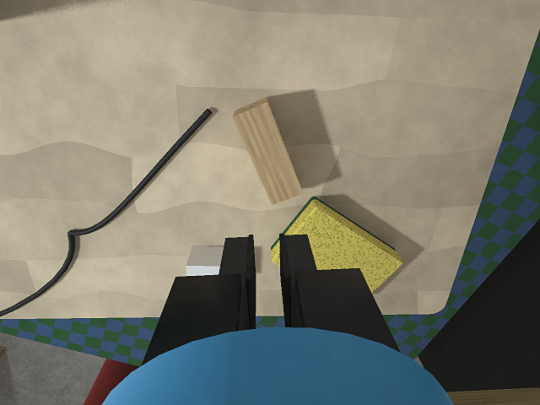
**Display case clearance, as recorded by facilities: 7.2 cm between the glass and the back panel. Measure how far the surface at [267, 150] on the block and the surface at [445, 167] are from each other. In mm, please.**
Approximately 176 millimeters.

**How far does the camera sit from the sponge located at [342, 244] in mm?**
Depth: 303 millimeters.

